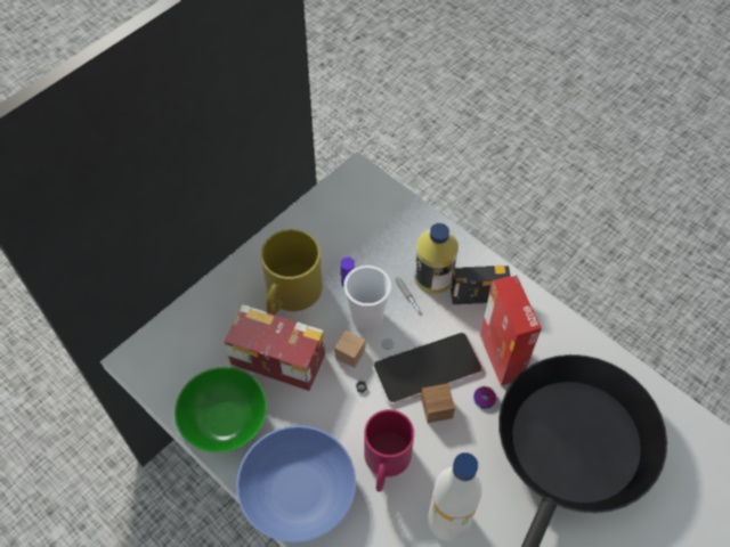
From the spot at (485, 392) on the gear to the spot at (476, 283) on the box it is 0.6 ft.
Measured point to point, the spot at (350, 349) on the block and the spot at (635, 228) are 4.3 ft apart.
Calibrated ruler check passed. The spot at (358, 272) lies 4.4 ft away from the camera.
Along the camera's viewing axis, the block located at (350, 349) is 4.4 ft out.
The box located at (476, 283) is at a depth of 4.5 ft.
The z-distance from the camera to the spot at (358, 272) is 4.4 ft.
